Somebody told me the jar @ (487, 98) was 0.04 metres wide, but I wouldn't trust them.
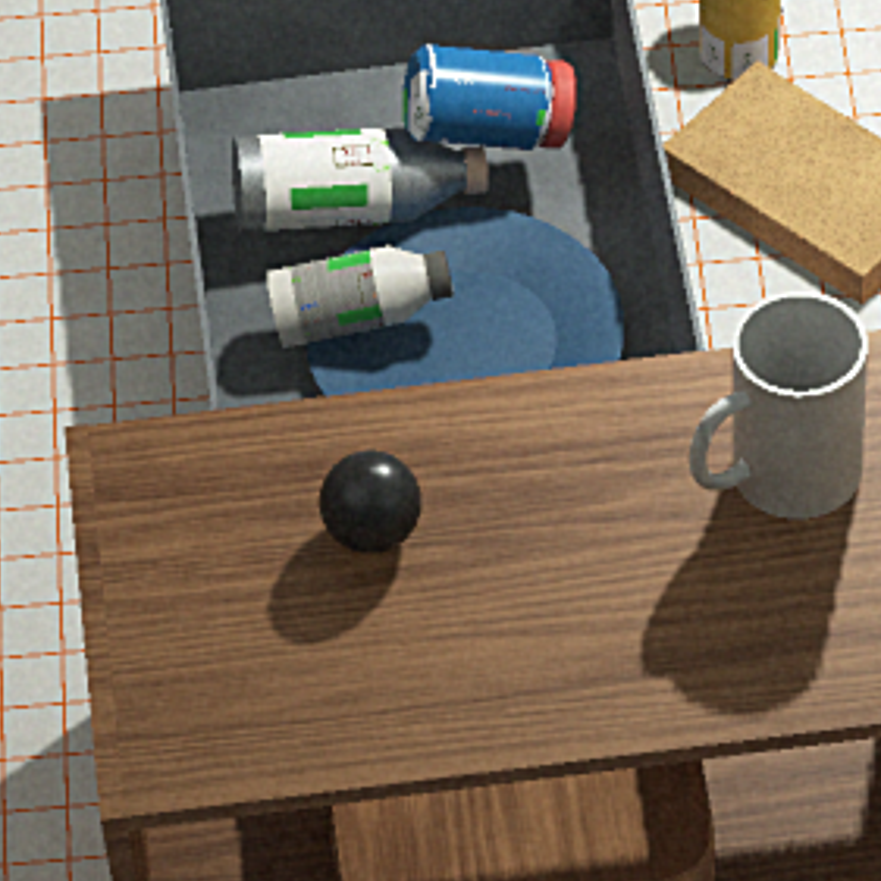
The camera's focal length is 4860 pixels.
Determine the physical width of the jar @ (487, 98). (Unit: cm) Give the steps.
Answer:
Depth: about 308.3 cm
Edges: (484, 146), (493, 53)
Size in the image = sqrt((493 - 484)^2 + (146 - 53)^2) = 93 px
Real size = depth * size in the image / focal length = 308.3 * 93 / 4860 = 5.9 cm
